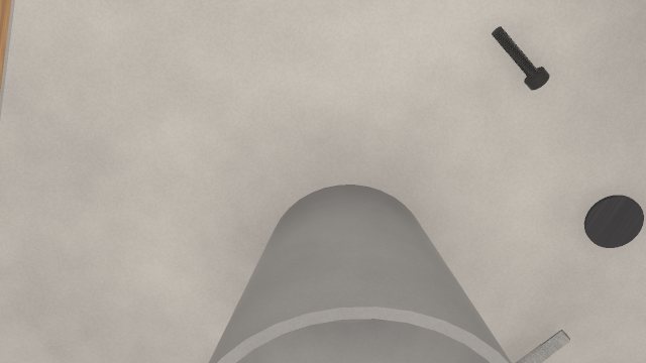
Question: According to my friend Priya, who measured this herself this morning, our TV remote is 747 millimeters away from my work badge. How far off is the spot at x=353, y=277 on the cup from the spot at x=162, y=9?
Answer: 113 millimeters

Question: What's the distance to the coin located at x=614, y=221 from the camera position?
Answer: 230 millimeters

